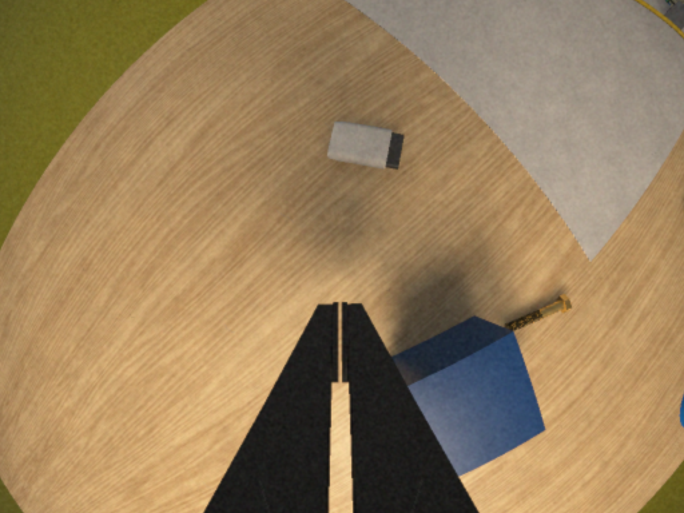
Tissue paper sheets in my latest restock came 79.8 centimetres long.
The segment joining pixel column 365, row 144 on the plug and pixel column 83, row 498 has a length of 38.2 centimetres.
